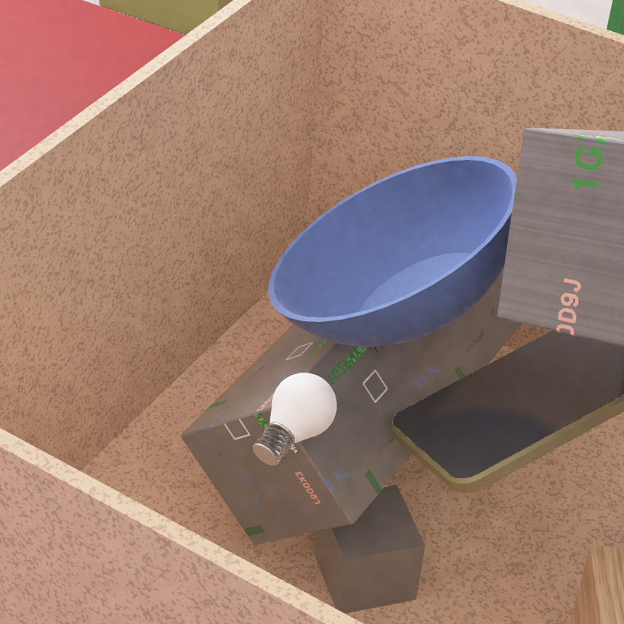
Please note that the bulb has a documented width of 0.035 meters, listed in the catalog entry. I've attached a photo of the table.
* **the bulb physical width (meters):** 0.035
